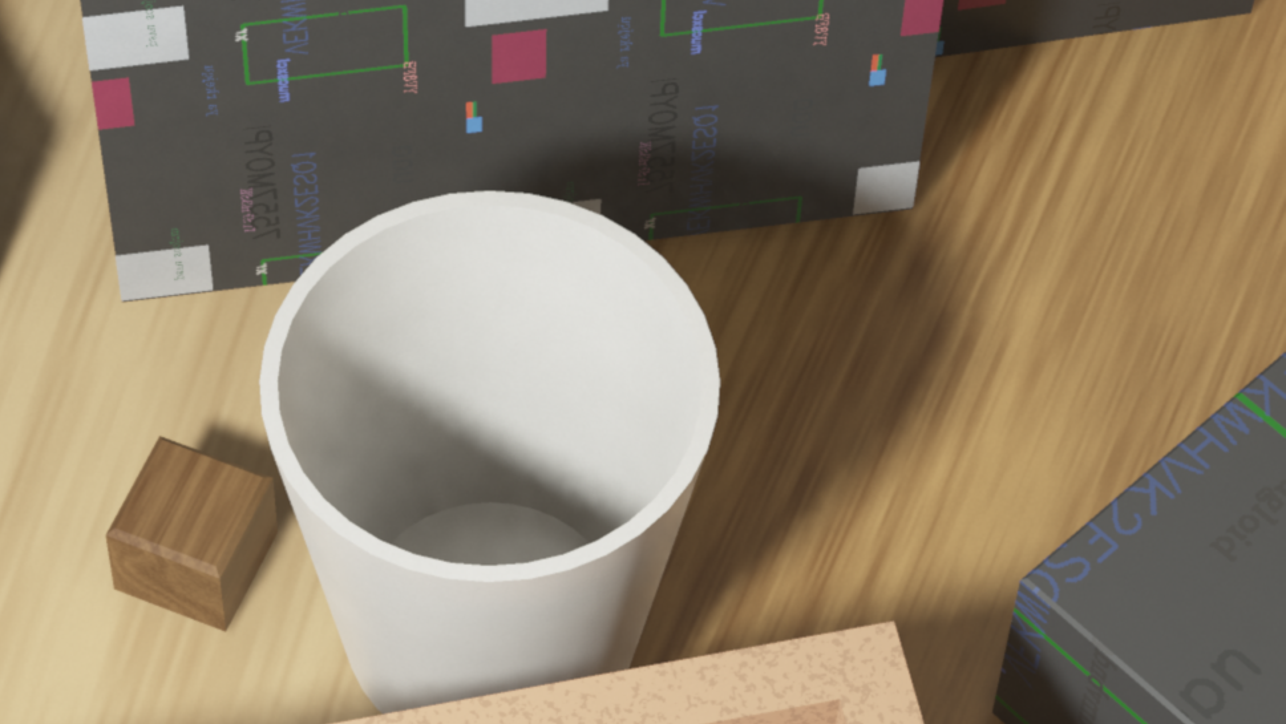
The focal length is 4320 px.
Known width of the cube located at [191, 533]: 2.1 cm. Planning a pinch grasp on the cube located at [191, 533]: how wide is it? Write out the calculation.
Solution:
Real size = 2.1 cm (your figure)
No estimate is needed, so the answer is 2.1 cm.
